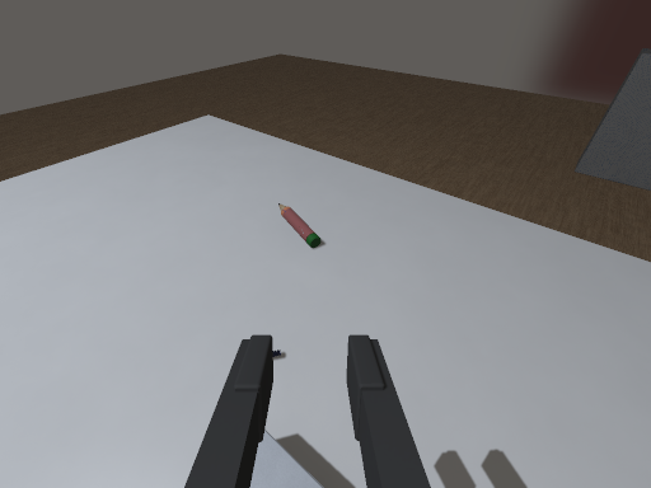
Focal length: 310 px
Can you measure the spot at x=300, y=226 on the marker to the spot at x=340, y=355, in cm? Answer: The straight-line distance between the spot at x=300, y=226 on the marker and the spot at x=340, y=355 is 16.9 centimetres.
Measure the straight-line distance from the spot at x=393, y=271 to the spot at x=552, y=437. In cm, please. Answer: A straight line from the spot at x=393, y=271 to the spot at x=552, y=437 would be 18.5 centimetres long.
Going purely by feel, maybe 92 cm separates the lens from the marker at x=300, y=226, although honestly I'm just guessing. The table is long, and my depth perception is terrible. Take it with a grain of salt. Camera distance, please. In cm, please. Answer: The marker at x=300, y=226 sits 38 centimetres from the camera.
